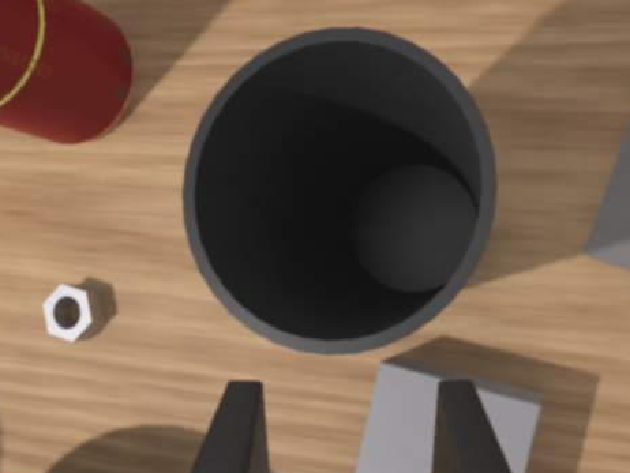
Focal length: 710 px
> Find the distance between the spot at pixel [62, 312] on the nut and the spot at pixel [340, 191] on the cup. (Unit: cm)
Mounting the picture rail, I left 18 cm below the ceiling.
The direct distance between the spot at pixel [62, 312] on the nut and the spot at pixel [340, 191] on the cup works out to 12.4 cm.
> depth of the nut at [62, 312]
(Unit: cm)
The nut at [62, 312] has a depth from the camera of 27.7 cm.
